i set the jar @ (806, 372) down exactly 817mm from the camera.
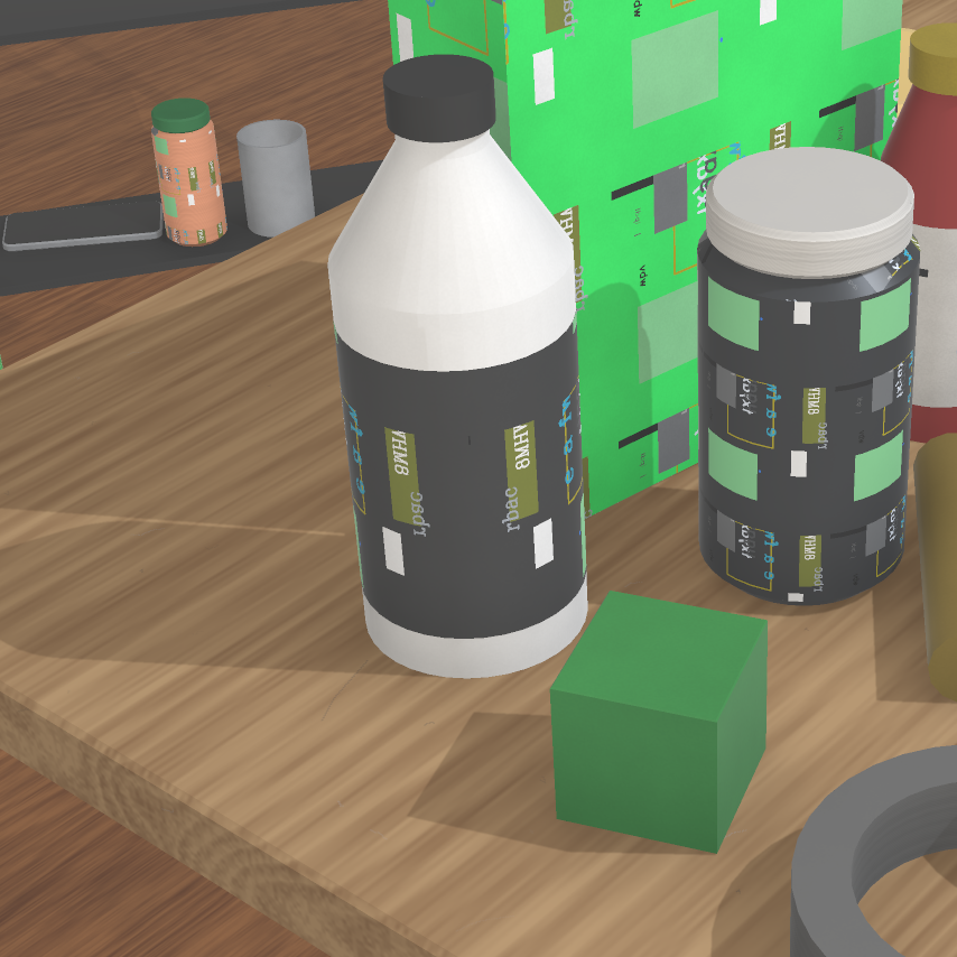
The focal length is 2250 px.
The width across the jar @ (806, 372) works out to 80mm.
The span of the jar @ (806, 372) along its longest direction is 175mm.
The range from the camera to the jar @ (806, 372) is 817mm.
